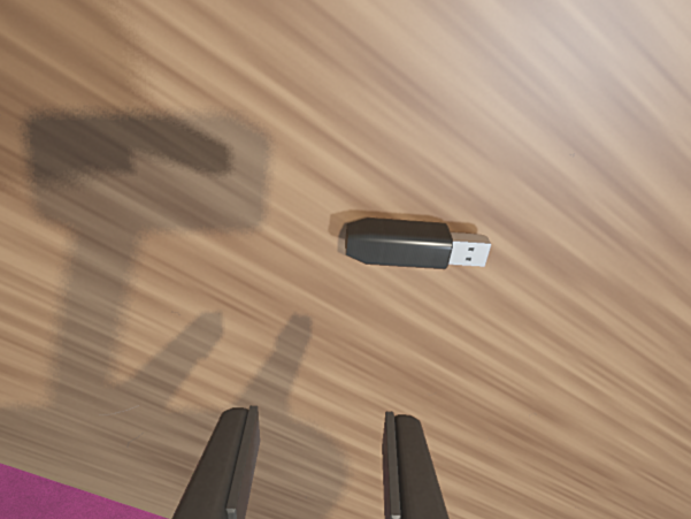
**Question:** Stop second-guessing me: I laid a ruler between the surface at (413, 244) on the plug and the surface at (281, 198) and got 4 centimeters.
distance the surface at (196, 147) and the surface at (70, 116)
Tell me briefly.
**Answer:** 3 centimeters

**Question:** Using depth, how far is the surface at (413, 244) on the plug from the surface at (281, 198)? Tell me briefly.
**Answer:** I get 4 centimeters.

